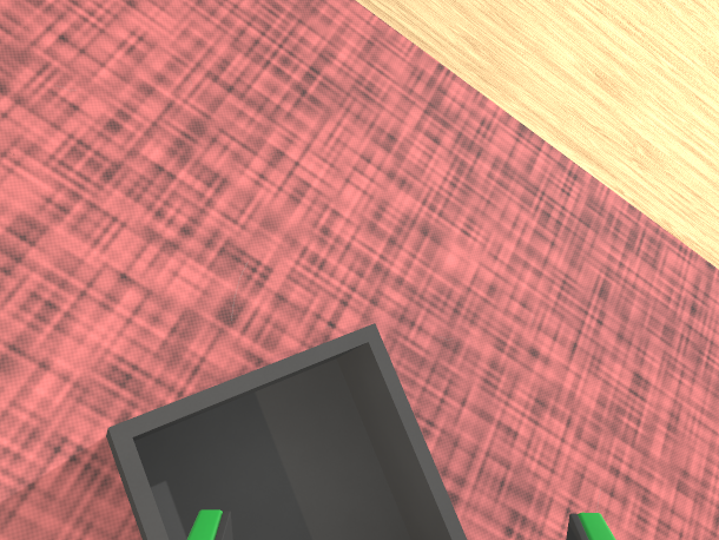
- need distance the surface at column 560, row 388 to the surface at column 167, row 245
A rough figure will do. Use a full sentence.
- Between the surface at column 560, row 388 and the surface at column 167, row 245, the distance is 8 inches.
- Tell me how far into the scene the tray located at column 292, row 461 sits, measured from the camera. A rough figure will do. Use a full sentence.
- Along the camera's viewing axis, the tray located at column 292, row 461 is 10 inches out.
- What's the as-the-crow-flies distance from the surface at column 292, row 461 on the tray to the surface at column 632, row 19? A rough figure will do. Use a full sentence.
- Going straight from the surface at column 292, row 461 on the tray to the surface at column 632, row 19 covers 78 inches.
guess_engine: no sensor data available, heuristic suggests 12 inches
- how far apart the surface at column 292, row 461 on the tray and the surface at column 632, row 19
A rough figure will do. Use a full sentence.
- Taking depth into account, the surface at column 292, row 461 on the tray and the surface at column 632, row 19 are 78 inches apart.
